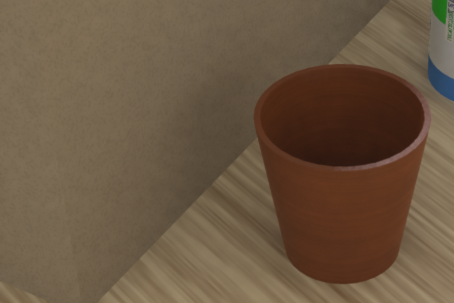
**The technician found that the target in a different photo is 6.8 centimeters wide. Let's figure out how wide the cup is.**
7.2 centimeters

